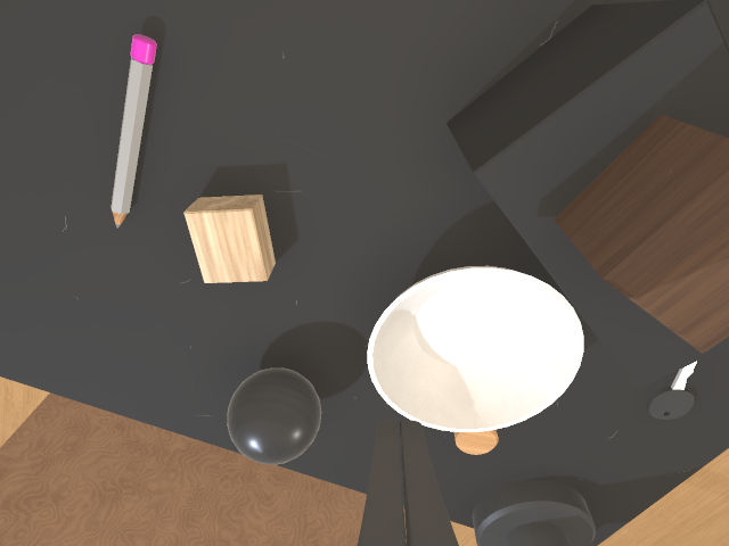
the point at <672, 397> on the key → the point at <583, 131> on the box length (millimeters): 234
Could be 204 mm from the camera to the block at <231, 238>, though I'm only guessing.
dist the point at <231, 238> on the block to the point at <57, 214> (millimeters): 106
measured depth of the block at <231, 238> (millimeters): 222
